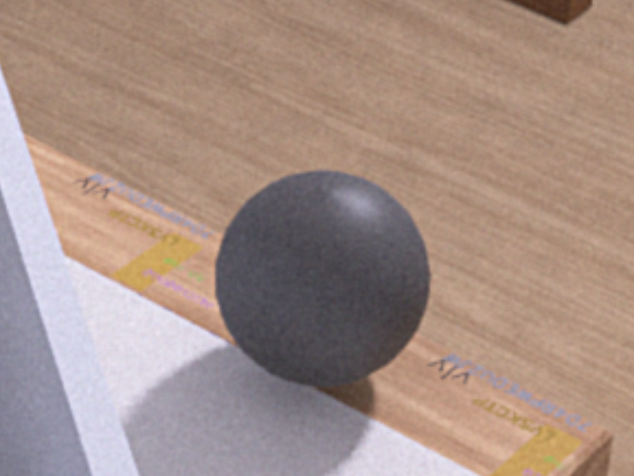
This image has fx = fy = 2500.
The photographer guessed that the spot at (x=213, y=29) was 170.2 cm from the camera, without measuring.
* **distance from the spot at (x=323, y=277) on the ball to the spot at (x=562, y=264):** 135.5 cm
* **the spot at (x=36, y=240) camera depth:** 63.6 cm
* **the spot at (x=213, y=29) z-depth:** 235 cm
